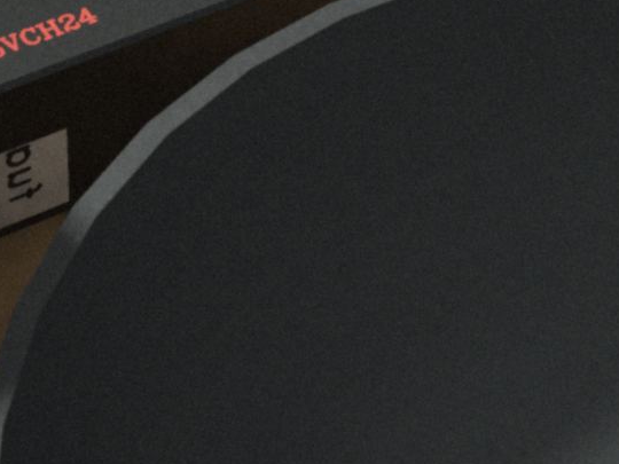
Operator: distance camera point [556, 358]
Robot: 26.9 cm.
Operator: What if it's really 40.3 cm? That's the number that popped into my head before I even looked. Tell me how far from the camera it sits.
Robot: 26.9 cm.
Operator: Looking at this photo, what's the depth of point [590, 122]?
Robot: 26.9 cm.
